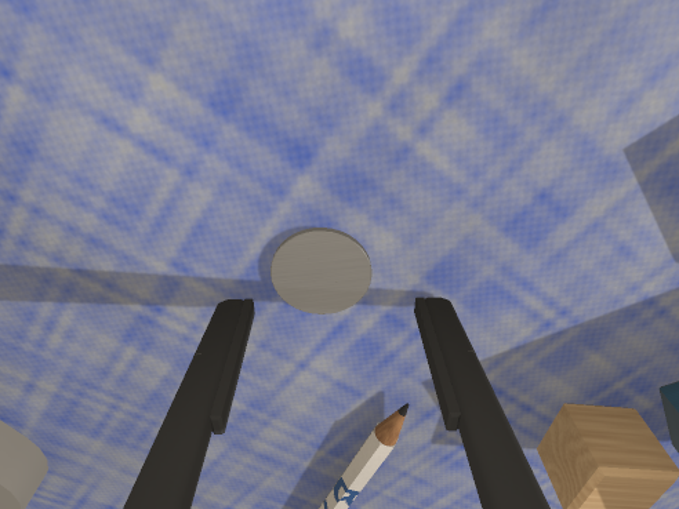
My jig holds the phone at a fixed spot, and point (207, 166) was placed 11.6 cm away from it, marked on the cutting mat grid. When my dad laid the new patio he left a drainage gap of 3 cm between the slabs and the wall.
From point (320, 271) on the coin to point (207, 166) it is 4.5 cm.
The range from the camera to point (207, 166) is 11.6 cm.
